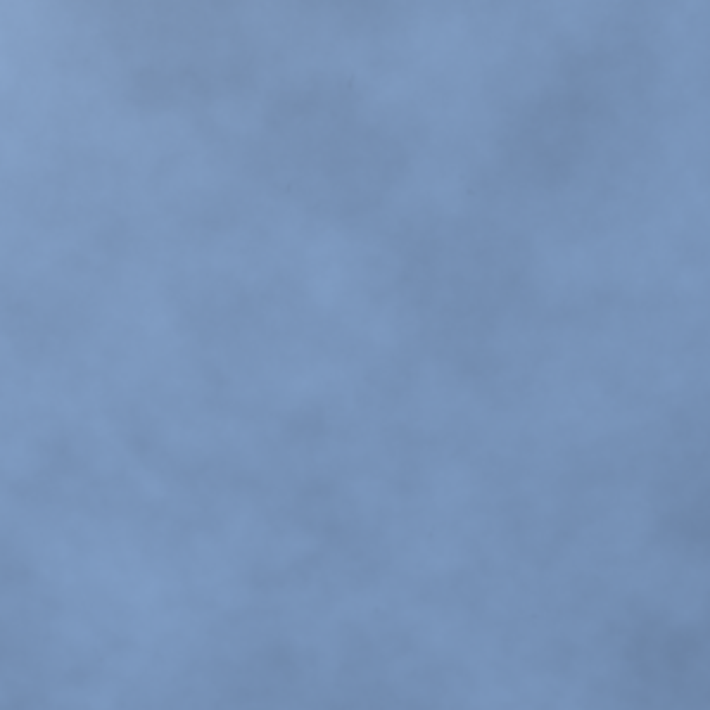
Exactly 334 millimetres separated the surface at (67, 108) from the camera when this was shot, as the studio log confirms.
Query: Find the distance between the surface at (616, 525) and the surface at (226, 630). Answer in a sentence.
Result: A straight line from the surface at (616, 525) to the surface at (226, 630) would be 125 millimetres long.
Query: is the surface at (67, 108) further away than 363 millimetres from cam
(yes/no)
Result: no
